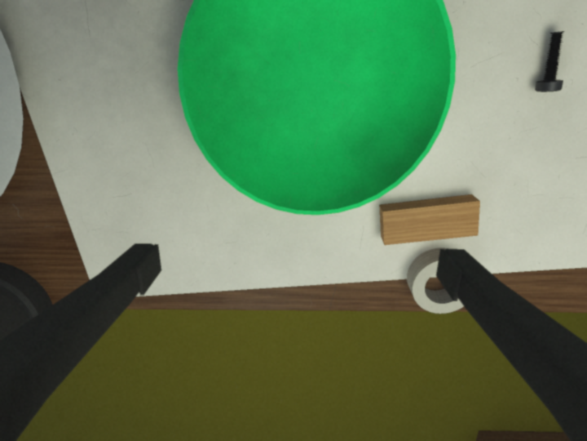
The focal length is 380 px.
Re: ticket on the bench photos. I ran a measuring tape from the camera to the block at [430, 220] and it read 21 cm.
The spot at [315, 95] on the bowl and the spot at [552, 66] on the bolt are 11.4 cm apart.
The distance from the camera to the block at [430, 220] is 21 cm.
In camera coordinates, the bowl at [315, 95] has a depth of 19.4 cm.
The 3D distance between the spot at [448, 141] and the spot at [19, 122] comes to 22.6 cm.
